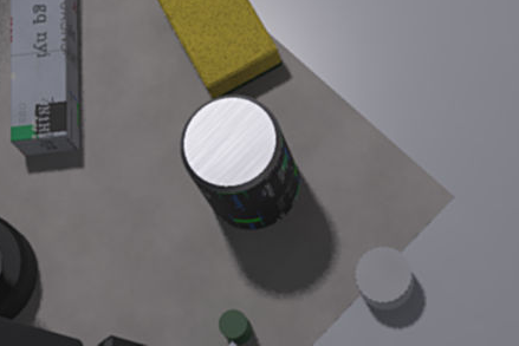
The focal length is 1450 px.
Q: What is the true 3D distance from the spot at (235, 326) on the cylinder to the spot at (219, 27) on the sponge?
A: Estimated: 9.4 inches.
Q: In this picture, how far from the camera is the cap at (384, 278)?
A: Approximately 42.2 inches.
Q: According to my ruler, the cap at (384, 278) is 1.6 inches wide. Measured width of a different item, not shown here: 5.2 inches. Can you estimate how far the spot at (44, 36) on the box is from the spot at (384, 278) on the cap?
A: I get 13.2 inches.
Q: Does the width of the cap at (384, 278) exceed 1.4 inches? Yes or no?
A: Yes.
